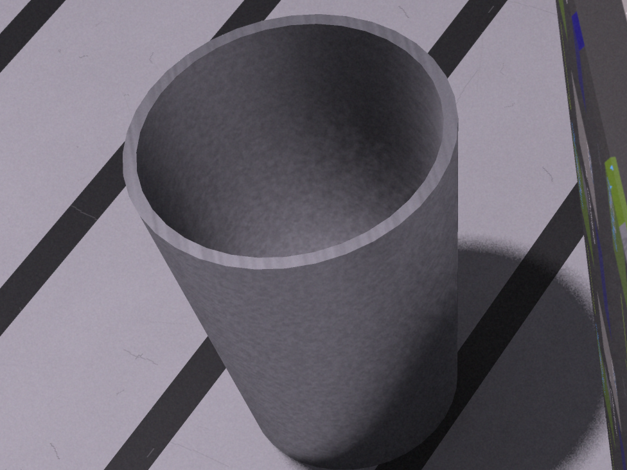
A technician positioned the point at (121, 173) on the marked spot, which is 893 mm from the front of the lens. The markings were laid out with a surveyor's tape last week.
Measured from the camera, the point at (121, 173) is 893 mm away.
